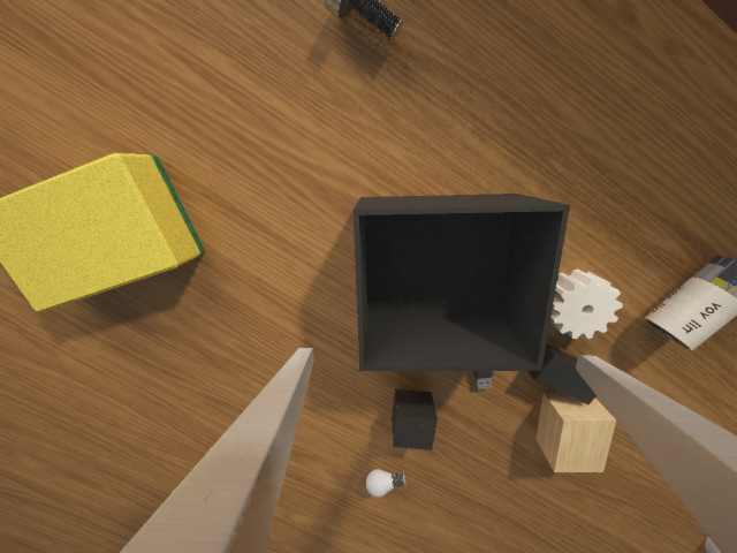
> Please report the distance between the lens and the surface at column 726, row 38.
The camera is separated from the surface at column 726, row 38 by 7.6 inches.
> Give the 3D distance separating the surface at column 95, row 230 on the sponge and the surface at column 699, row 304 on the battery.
The straight-line distance between the surface at column 95, row 230 on the sponge and the surface at column 699, row 304 on the battery is 15.7 inches.
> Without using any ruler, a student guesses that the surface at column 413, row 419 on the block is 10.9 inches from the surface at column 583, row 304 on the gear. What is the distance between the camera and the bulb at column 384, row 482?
The camera is separated from the bulb at column 384, row 482 by 11.6 inches.
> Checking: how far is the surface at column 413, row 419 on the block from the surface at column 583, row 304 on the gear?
The straight-line distance between the surface at column 413, row 419 on the block and the surface at column 583, row 304 on the gear is 5.9 inches.
